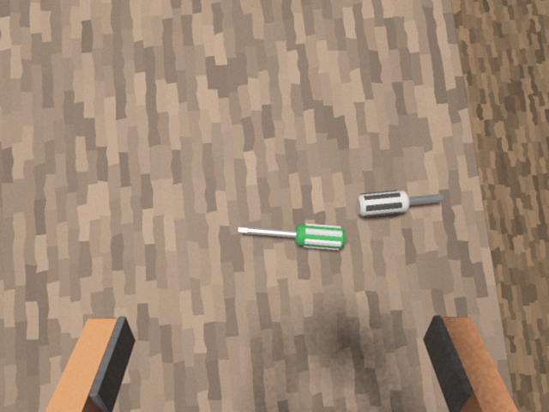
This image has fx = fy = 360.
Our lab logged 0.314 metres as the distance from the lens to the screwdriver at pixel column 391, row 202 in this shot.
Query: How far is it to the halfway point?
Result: 0.157 metres
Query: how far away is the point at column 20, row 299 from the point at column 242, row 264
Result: 0.2 metres
